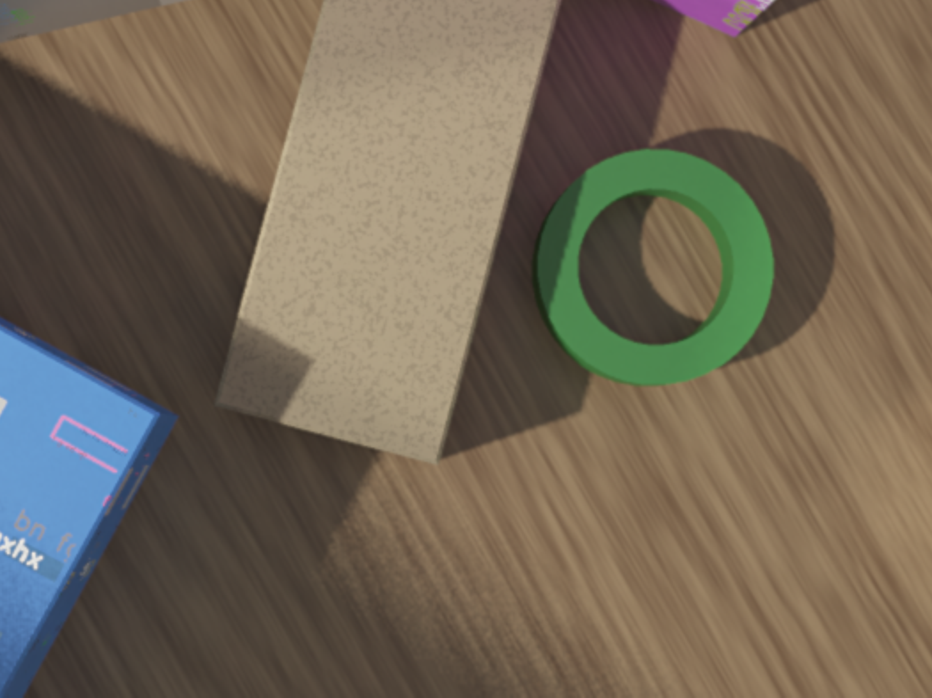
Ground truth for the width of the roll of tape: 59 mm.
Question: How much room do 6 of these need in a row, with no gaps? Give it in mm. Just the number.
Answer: 354

